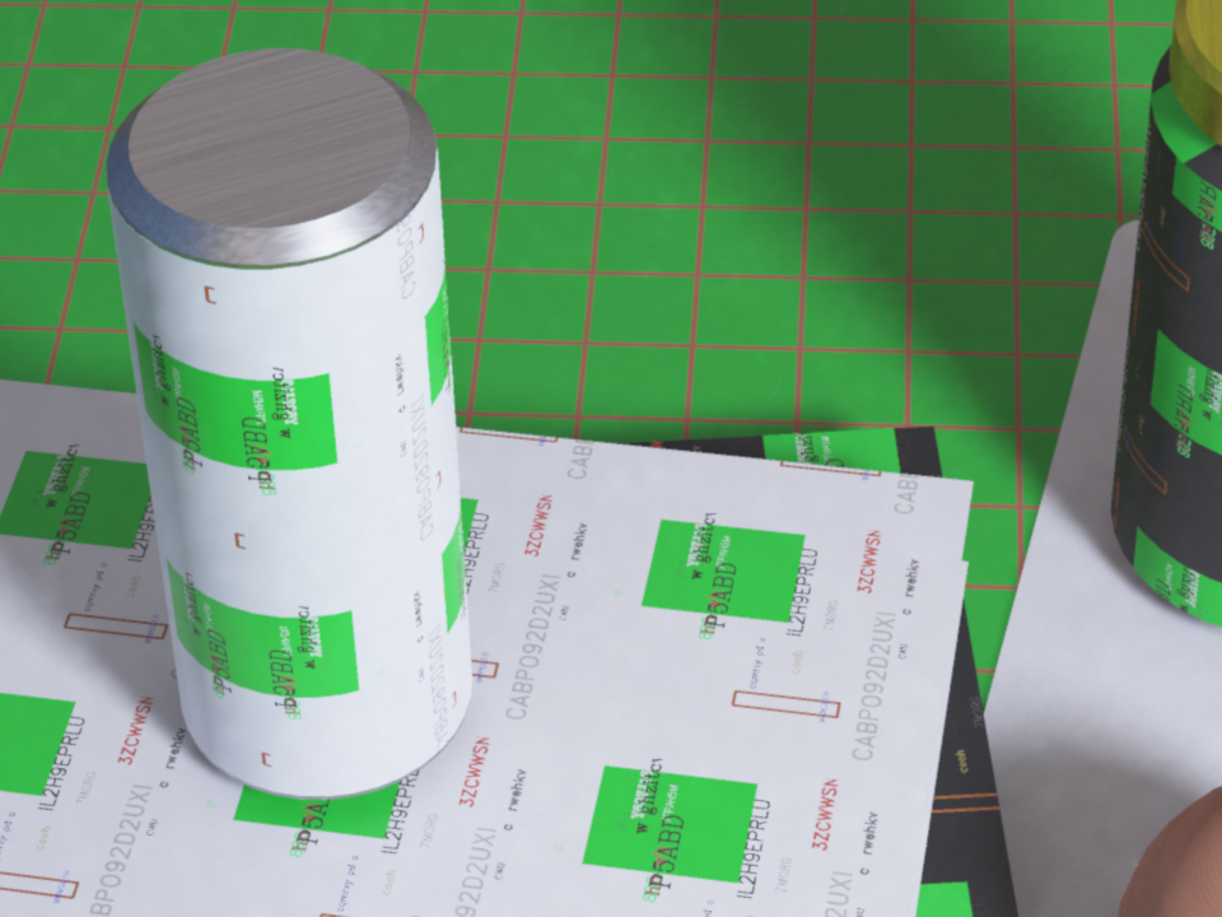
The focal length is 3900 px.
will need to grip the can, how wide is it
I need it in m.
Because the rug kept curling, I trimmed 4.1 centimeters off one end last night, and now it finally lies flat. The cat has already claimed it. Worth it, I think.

0.052

